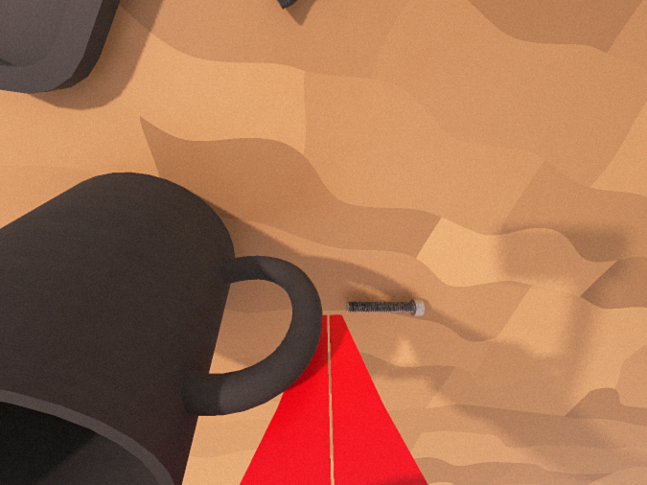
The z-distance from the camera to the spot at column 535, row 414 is 255mm.
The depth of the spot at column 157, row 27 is 106mm.
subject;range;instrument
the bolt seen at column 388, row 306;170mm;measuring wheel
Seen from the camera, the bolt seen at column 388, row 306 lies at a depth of 170mm.
